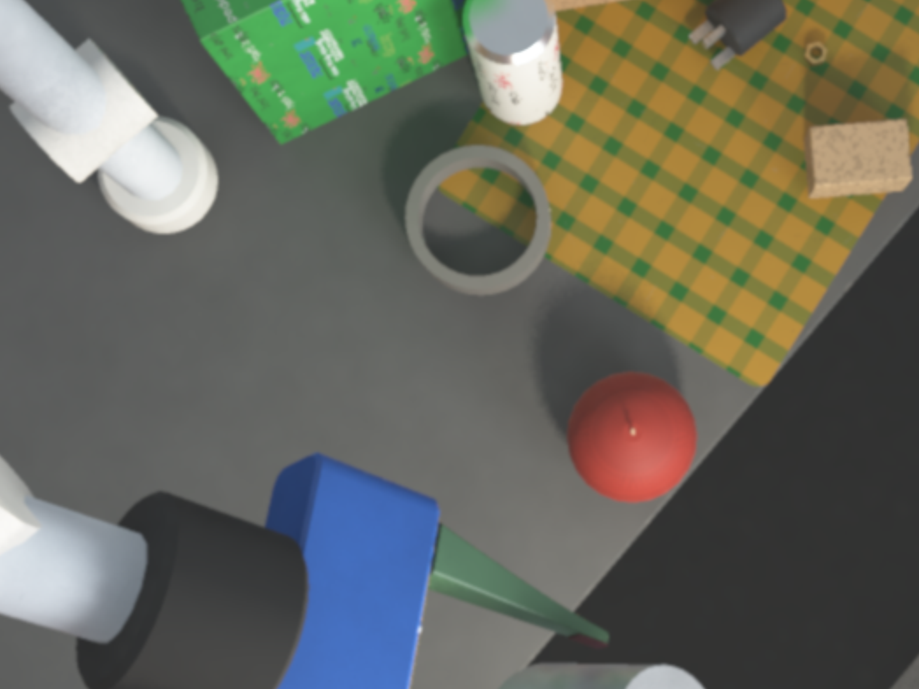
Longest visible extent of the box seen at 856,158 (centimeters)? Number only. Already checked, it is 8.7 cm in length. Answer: 8.7
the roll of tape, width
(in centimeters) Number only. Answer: 12.2
